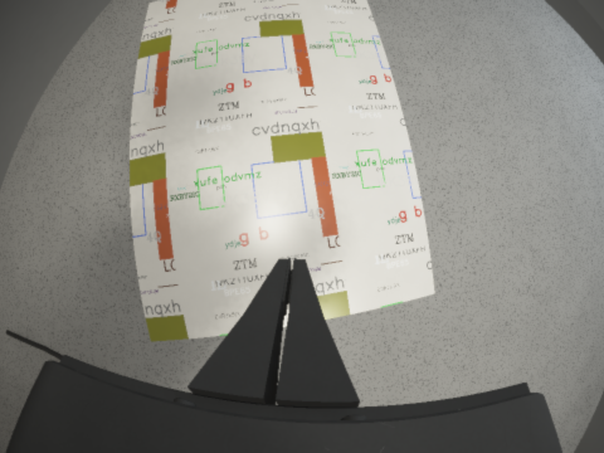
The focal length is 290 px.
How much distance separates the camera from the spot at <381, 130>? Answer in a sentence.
The distance between the lens and the spot at <381, 130> is 20.2 centimetres.
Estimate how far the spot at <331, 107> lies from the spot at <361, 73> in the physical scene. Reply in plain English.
Straight-line distance, the spot at <361, 73> to the spot at <331, 107>: 4.4 centimetres.
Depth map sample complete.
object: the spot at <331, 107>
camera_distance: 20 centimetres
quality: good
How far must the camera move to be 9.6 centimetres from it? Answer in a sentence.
That comes to 10.4 centimetres.
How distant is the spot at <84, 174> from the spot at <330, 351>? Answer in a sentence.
Measured point to point, the spot at <330, 351> and the spot at <84, 174> are 21.9 centimetres apart.
